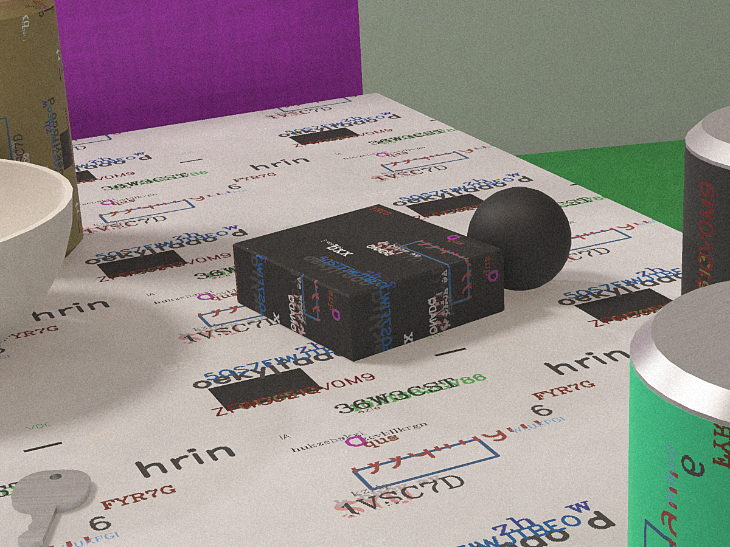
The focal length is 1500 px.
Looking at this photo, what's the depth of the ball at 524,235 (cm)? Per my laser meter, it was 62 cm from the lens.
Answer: 62 cm
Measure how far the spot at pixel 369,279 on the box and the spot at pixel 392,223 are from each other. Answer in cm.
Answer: About 6.9 cm
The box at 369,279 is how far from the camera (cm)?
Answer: About 58.9 cm
